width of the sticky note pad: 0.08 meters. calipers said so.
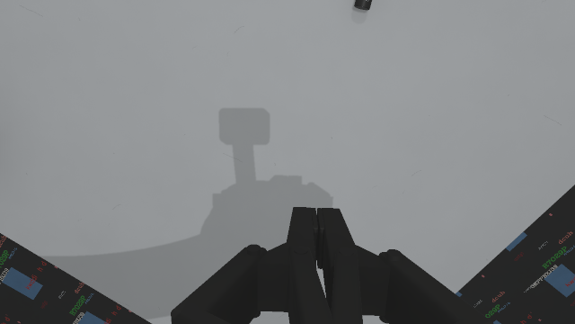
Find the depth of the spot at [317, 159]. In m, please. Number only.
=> 0.26
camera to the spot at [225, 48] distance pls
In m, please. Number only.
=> 0.24
